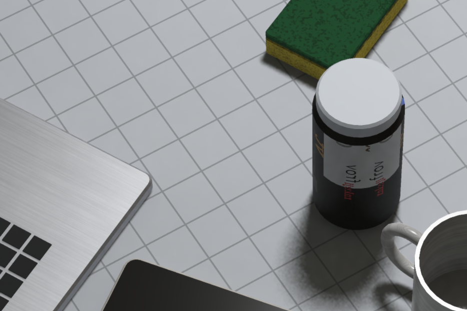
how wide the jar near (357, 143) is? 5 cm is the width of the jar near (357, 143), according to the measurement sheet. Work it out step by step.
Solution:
True span = 5.0 cm (your figure)
So the width is 5.0 cm.
